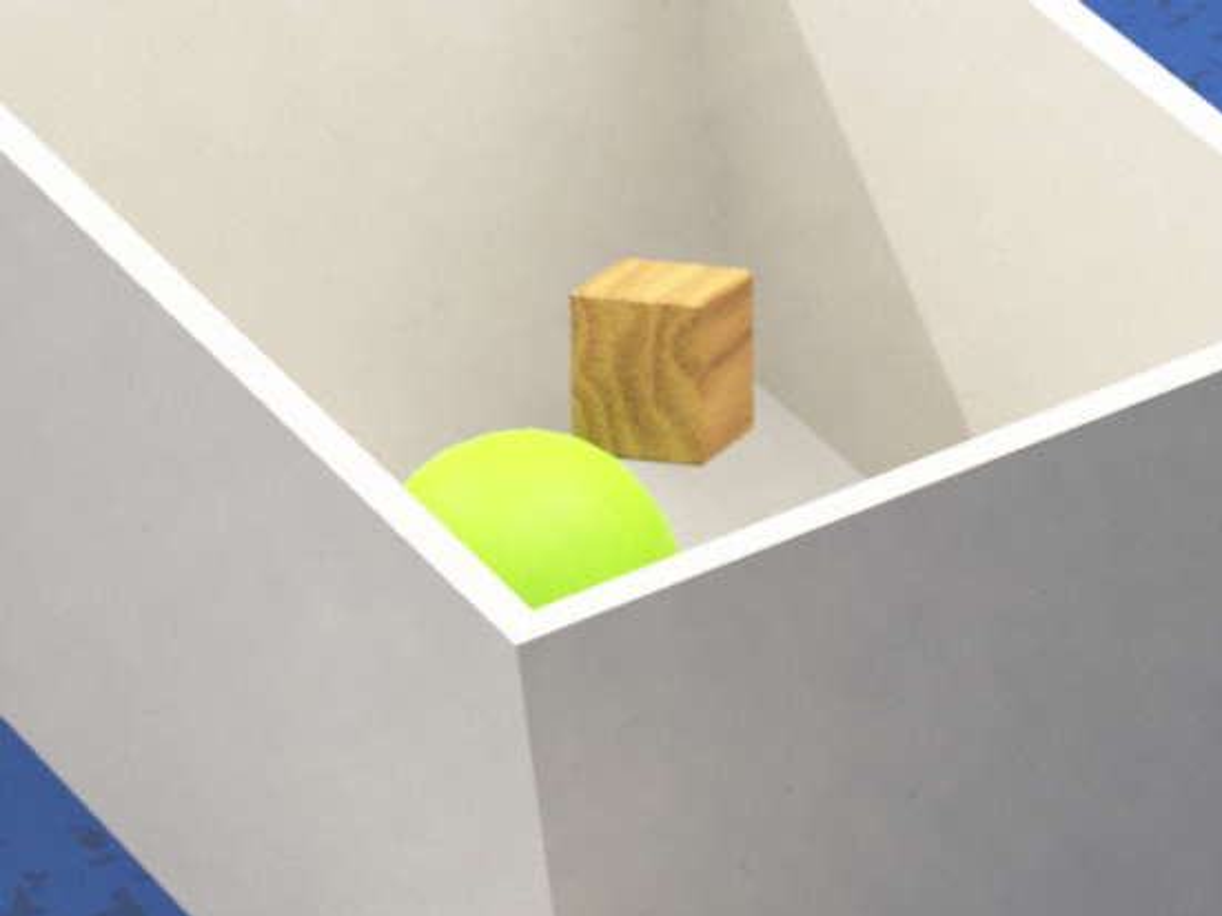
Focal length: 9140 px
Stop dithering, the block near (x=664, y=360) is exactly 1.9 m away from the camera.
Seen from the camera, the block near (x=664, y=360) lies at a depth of 1.9 m.
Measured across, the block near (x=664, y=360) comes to 0.04 m.
